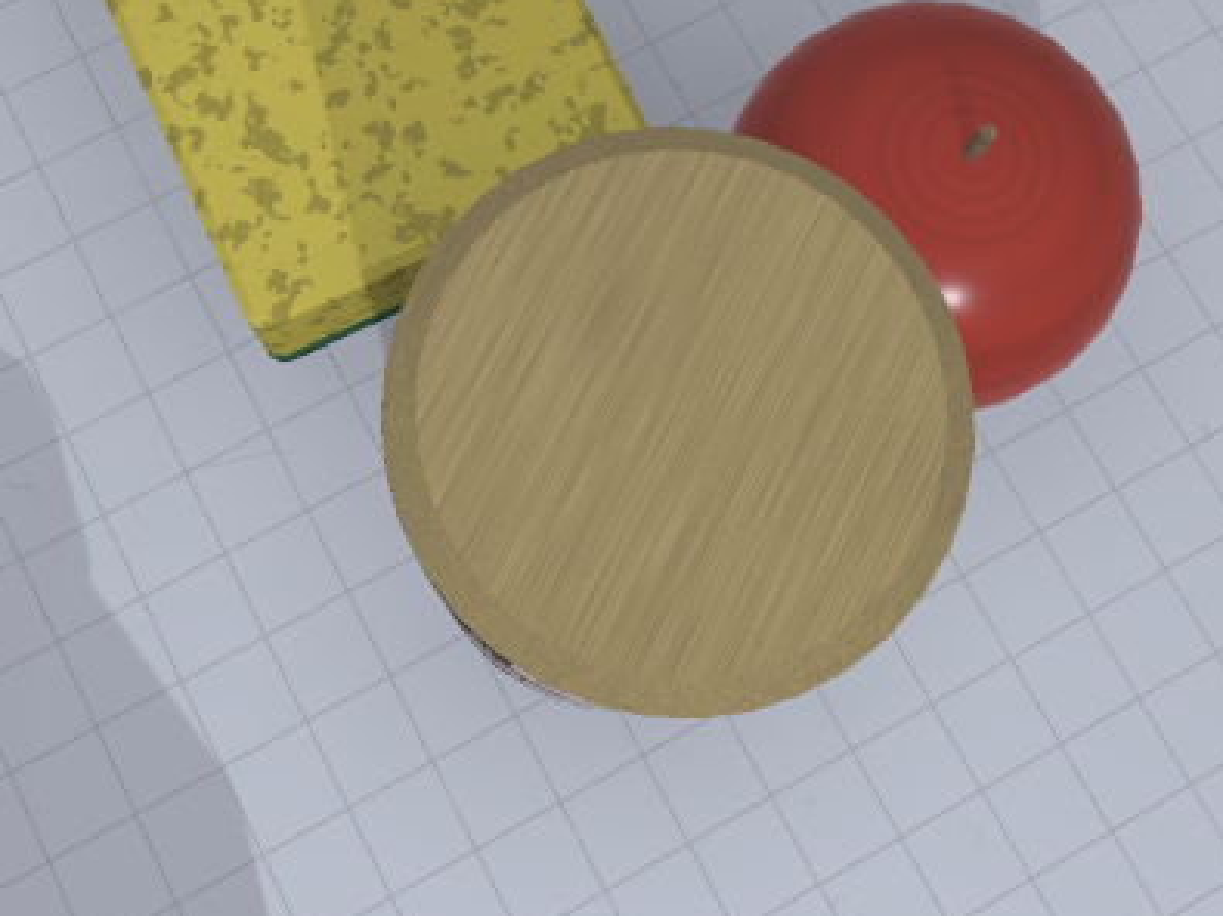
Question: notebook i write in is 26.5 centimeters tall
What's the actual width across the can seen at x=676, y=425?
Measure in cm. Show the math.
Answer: Depth ≈ 19.9 cm
Edges: (382, 423), (973, 423)
Span in pixels = 973 - 382 = 591 px
Focal length ≈ 1820 px
Physical span = depth * span in pixels / focal length = 19.9 * 591 / 1820 = 6.5 cm
